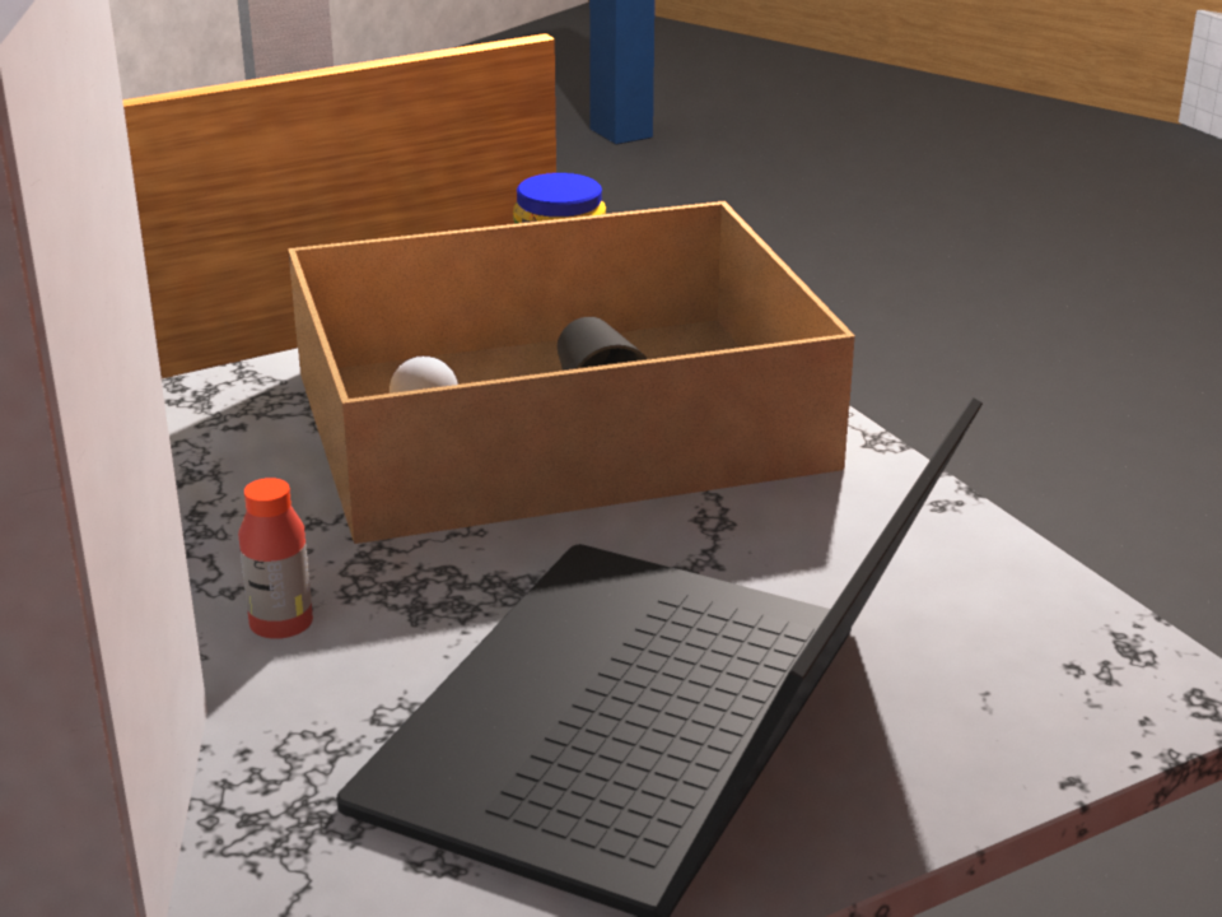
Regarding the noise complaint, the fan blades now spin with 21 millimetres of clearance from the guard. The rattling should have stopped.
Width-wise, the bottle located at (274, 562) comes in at 43 millimetres.
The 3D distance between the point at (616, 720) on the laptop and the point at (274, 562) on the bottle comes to 260 millimetres.
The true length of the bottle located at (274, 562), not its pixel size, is 113 millimetres.
